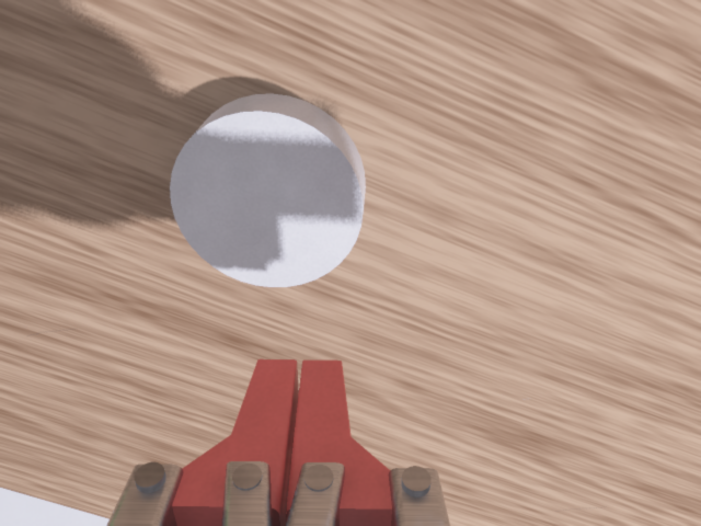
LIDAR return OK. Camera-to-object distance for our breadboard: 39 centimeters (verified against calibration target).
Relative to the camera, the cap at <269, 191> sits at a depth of 15.2 centimeters.
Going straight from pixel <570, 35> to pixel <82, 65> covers 12.5 centimeters.
